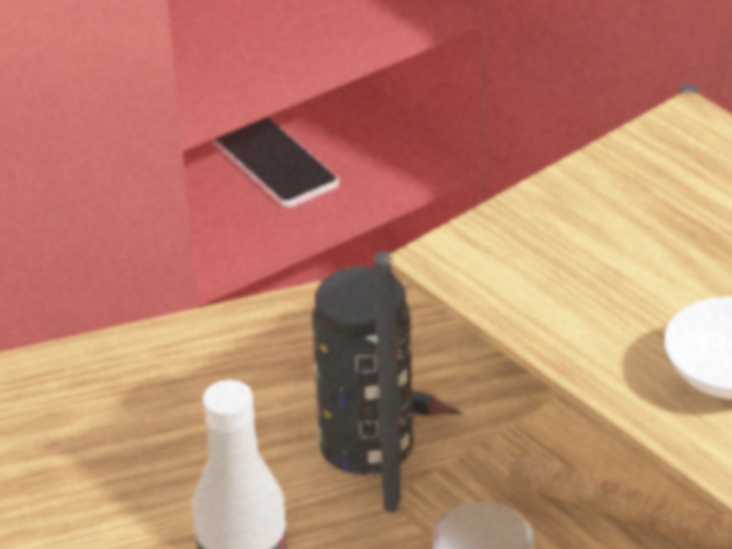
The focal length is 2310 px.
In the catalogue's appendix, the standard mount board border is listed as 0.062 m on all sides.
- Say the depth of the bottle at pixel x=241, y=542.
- 1.5 m
